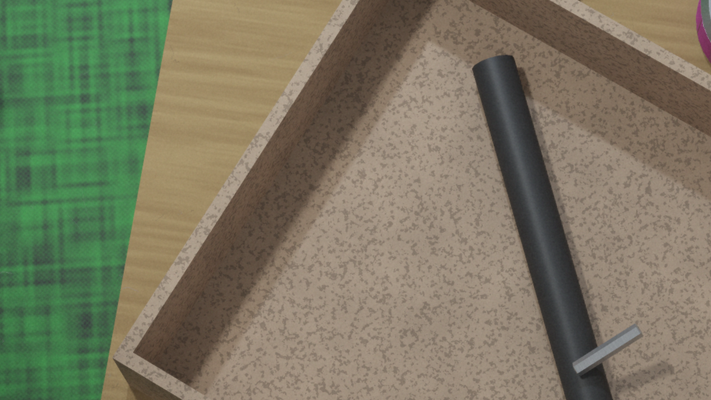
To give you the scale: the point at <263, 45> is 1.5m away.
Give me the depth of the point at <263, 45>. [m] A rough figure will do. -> 1.5m
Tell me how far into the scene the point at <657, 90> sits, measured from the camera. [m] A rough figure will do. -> 1.5m
